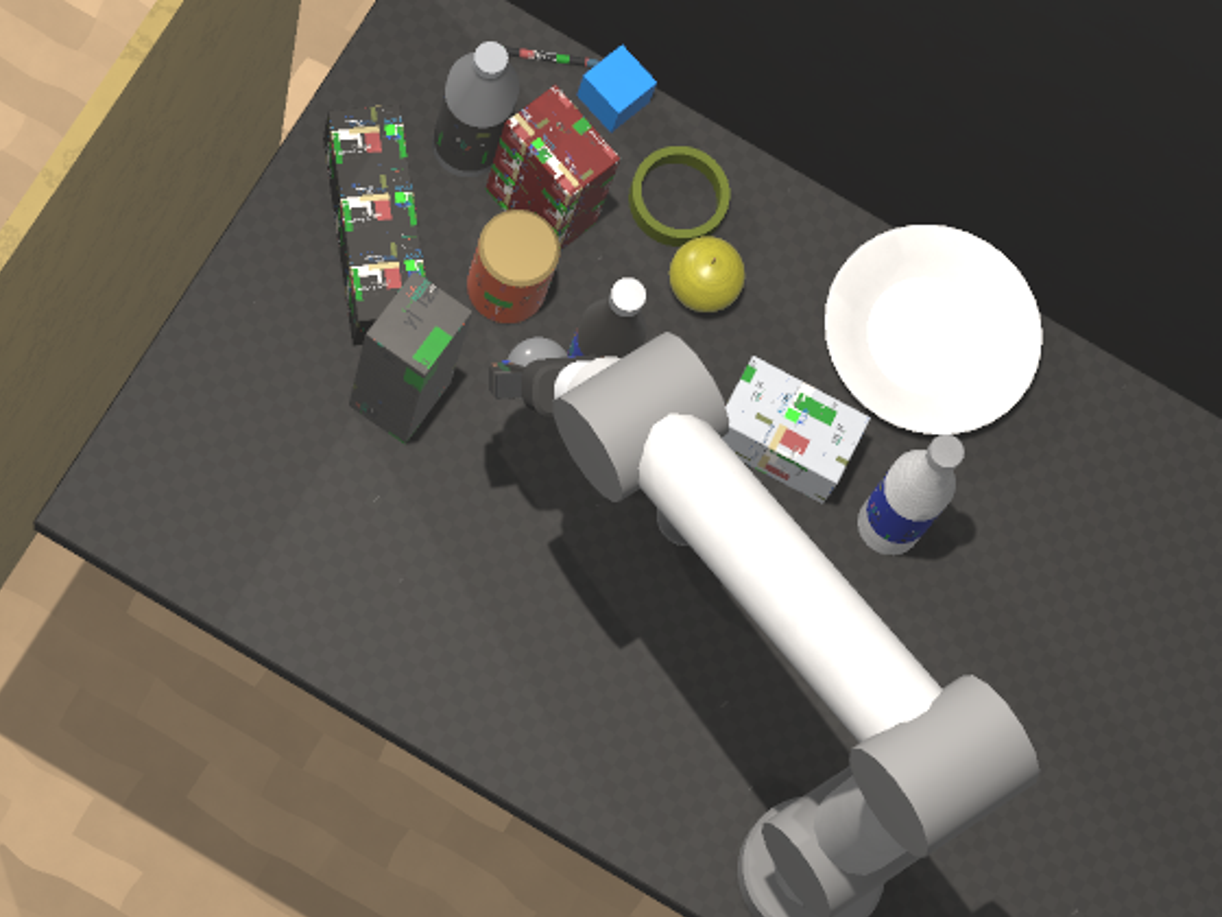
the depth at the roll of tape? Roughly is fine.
About 11 ft
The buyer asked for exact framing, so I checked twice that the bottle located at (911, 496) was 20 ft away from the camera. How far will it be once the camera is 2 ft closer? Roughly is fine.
18 ft
